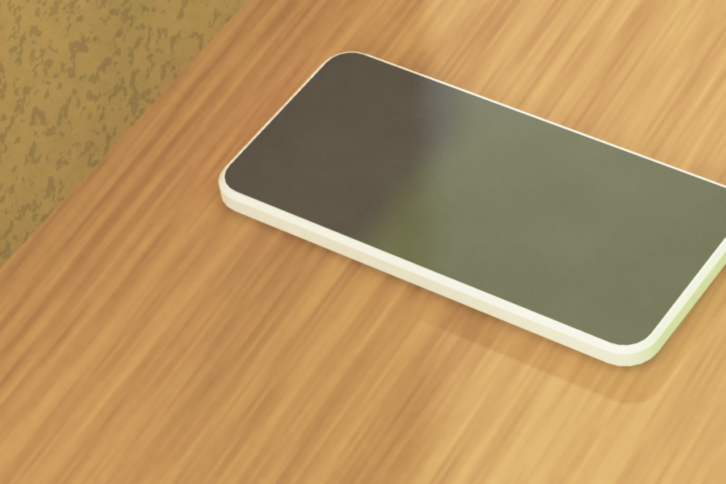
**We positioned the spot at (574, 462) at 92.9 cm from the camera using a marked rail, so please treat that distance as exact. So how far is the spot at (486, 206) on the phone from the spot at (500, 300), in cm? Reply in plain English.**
It comes to 4.5 cm.

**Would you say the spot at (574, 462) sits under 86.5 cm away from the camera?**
no

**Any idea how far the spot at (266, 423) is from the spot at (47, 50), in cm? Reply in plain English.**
It comes to 15.4 cm.

